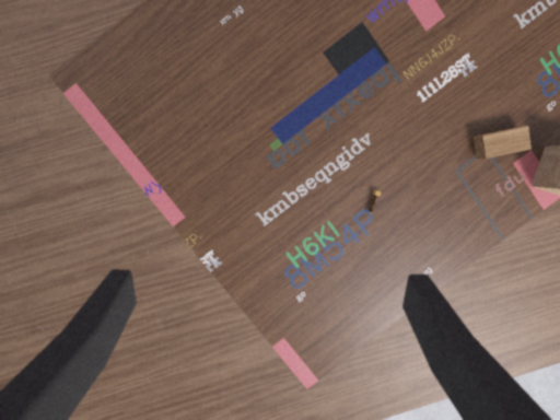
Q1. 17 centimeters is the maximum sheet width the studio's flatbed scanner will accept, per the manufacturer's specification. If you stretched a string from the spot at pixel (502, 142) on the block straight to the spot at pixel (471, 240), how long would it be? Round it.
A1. About 9 centimeters

